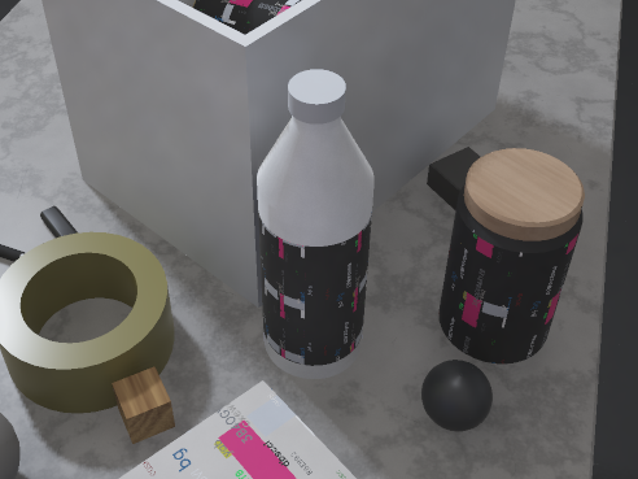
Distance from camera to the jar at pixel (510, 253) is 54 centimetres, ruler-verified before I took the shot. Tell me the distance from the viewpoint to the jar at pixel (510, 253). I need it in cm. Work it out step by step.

Depth ≈ 54.0 cm, as given
Answer: 54.0 cm
